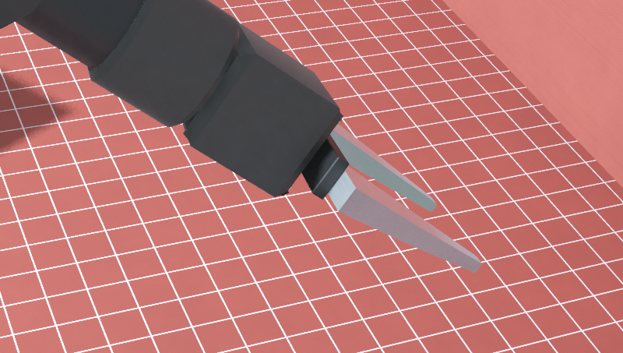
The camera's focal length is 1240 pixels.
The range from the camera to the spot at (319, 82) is 53.9 centimetres.
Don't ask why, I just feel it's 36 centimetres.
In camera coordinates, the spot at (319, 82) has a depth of 53.9 centimetres.
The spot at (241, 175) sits 51.1 centimetres from the camera.
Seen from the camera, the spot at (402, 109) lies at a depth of 100.5 centimetres.
